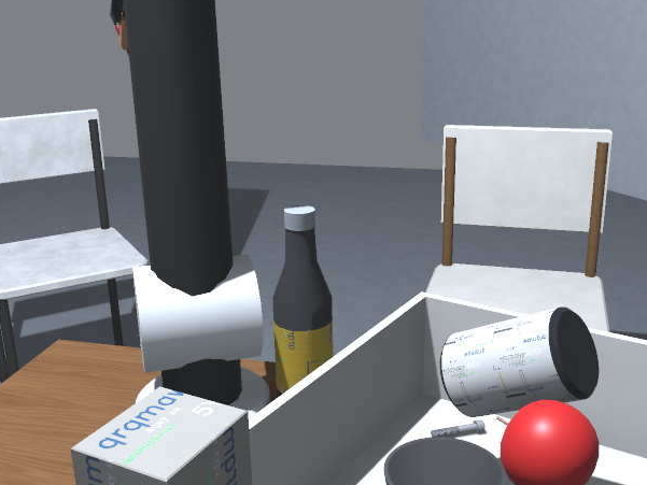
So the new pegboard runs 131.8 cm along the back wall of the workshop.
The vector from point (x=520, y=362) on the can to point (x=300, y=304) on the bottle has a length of 23.4 cm.
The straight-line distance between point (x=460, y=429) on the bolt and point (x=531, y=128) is 137.4 cm.
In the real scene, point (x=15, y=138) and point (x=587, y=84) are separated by 339.4 cm, point to point.
